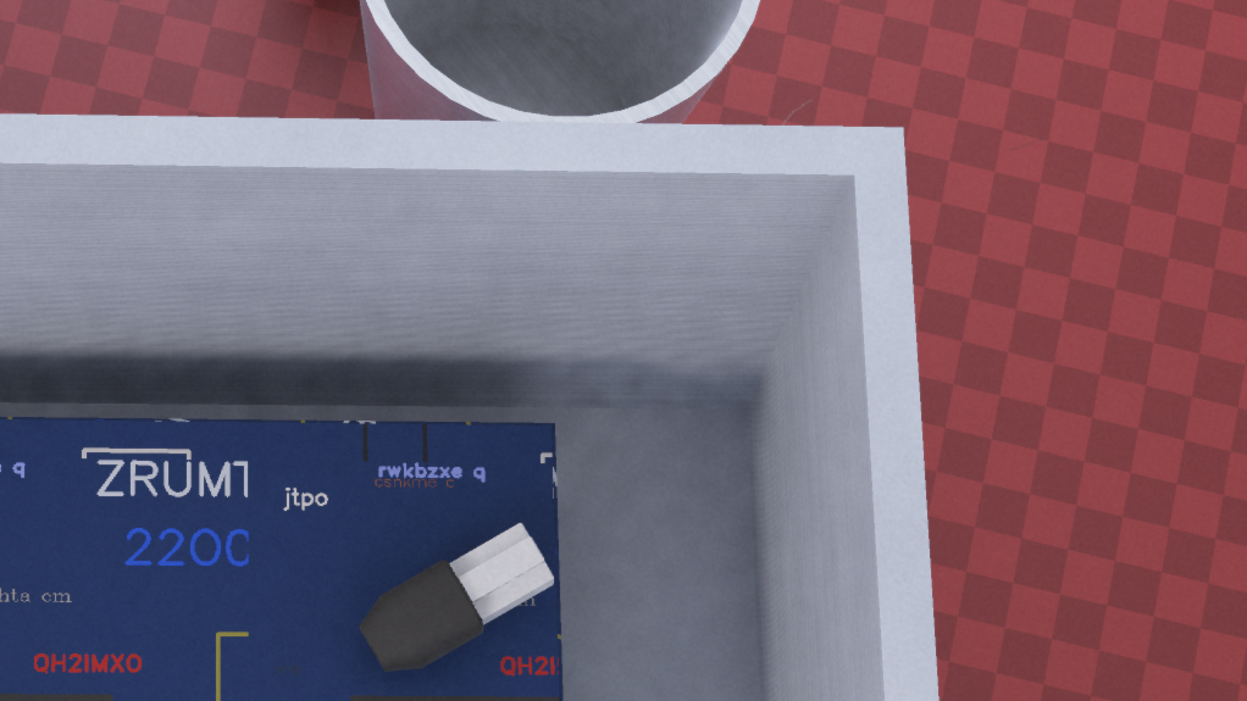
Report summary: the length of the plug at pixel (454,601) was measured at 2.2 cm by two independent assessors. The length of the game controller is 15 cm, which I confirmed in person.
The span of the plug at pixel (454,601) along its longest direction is 2.2 cm.
